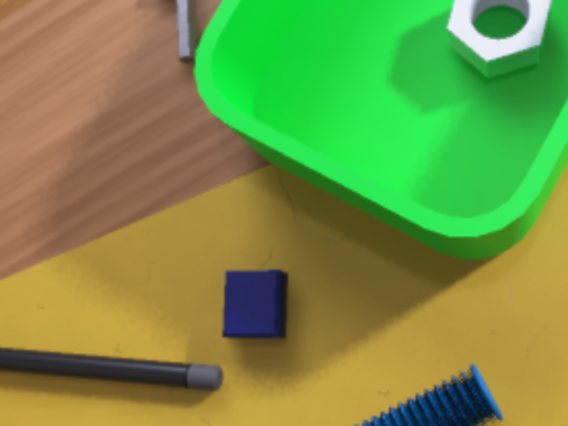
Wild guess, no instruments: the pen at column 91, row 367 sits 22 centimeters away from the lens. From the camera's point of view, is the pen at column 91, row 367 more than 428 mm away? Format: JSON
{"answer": false}
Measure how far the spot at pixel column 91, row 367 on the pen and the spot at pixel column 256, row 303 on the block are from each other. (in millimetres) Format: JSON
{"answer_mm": 67}
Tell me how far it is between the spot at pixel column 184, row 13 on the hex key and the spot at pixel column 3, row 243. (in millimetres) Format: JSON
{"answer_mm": 118}
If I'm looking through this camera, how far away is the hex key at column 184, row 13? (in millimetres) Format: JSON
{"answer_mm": 323}
